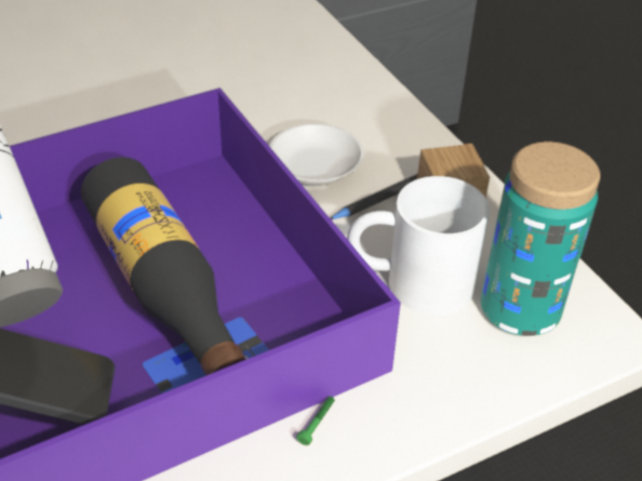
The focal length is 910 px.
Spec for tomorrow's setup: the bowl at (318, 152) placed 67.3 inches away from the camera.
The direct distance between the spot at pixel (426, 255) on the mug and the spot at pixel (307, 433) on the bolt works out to 6.3 inches.
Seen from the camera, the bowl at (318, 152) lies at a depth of 34.3 inches.
